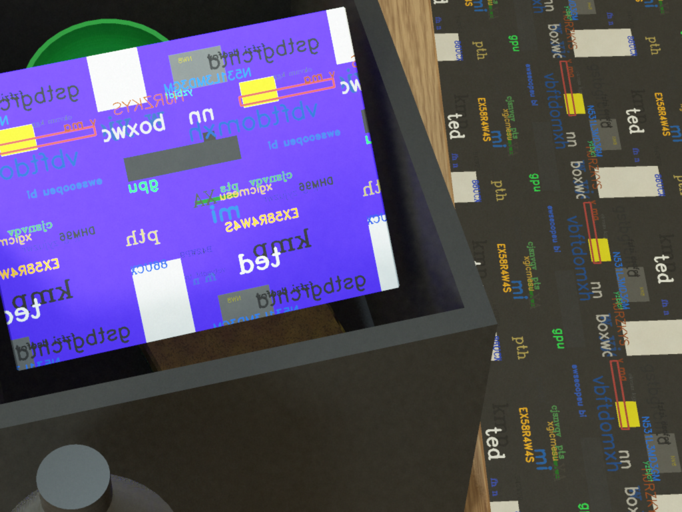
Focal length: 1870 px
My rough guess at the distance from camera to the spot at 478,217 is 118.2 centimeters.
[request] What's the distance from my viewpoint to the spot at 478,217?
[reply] Roughly 239.8 centimeters.
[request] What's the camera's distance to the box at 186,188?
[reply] 97.4 centimeters.
